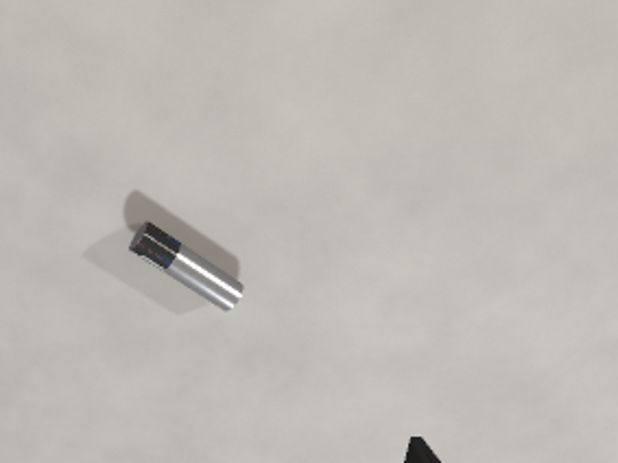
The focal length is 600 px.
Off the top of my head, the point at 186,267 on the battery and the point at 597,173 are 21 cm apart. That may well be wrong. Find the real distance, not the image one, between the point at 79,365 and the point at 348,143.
About 21 cm.

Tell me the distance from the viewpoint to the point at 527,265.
About 36.6 cm.

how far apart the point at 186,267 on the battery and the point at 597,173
About 21.5 cm.

